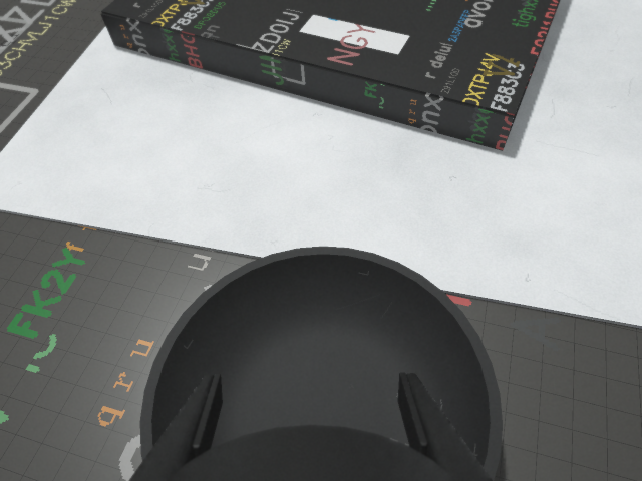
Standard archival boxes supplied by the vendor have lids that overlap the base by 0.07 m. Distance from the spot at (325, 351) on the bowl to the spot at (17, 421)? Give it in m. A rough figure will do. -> 0.1
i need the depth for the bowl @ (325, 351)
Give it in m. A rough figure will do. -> 0.16
